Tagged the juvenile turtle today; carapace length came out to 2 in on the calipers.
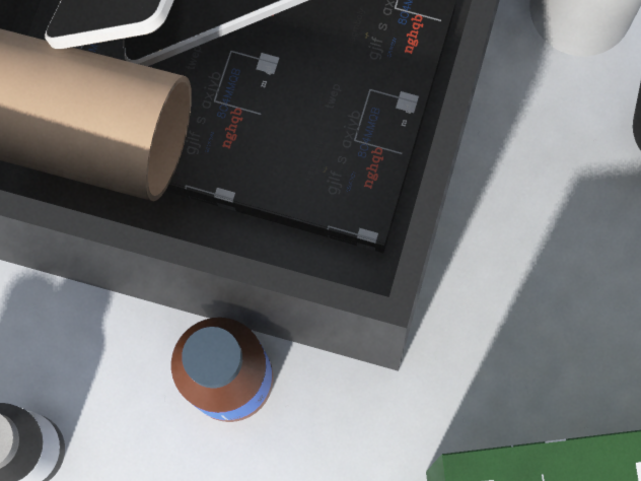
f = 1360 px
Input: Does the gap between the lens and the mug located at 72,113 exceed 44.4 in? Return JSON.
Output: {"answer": false}
